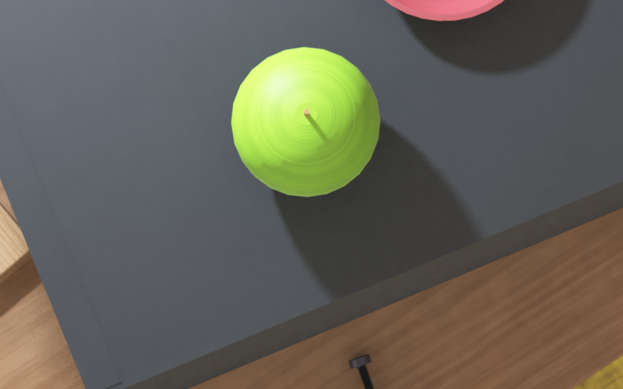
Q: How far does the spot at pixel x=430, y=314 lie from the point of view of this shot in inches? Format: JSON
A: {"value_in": 68.1}
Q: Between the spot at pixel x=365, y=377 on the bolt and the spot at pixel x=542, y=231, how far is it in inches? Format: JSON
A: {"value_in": 9.8}
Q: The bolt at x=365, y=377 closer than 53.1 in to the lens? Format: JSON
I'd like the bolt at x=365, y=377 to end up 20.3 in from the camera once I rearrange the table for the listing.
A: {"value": false}
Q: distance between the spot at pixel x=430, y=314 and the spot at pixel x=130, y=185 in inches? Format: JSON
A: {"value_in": 20.8}
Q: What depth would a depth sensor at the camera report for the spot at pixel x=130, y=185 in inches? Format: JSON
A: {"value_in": 48.7}
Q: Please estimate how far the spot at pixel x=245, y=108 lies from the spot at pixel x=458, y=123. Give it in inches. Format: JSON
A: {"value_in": 4.6}
